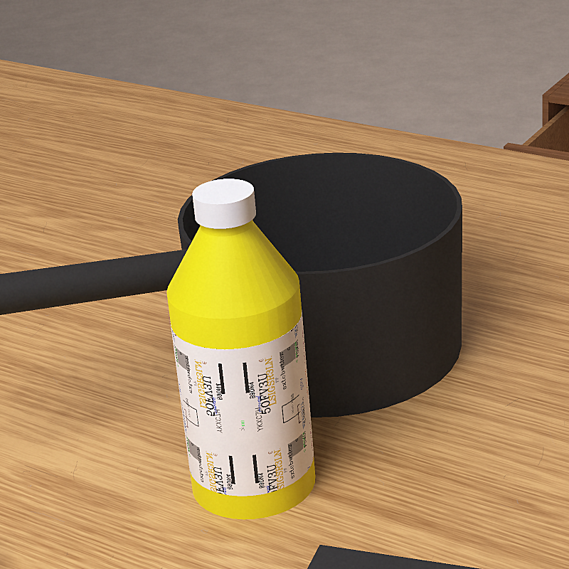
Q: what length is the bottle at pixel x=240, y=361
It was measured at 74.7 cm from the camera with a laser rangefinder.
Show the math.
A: Depth: about 74.7 cm (as stated)
Endpoints: (221, 179), (258, 517)
Span in pixels = sqrt((258 - 221)^2 + (517 - 179)^2) = 340 px
Focal length: about 1470 px
Actual span = depth * span in pixels / focal length = 74.7 * 340 / 1470 = 17.3 cm
